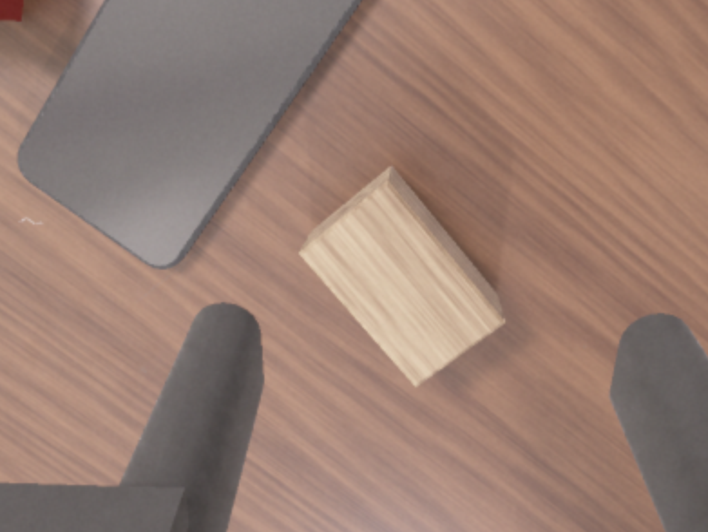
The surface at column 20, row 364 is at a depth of 11.9in.
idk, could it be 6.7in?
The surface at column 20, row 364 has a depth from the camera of 11.9in.
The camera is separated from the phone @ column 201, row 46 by 10in.
